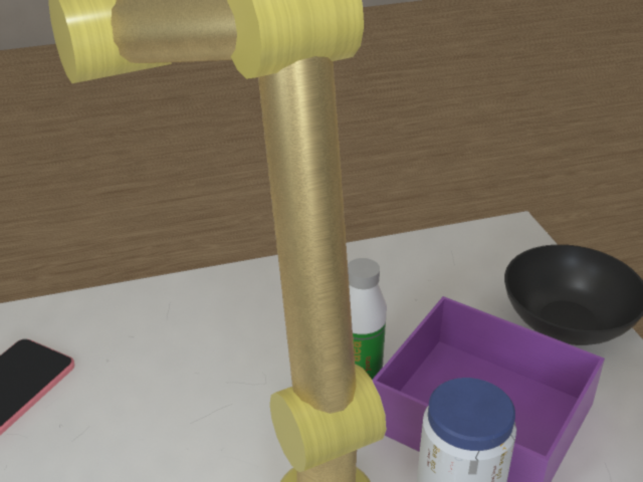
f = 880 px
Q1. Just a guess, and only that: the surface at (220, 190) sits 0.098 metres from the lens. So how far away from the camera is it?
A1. 2.77 metres

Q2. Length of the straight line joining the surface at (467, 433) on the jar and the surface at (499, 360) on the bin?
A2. 0.246 metres

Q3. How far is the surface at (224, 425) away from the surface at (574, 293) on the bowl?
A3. 0.42 metres

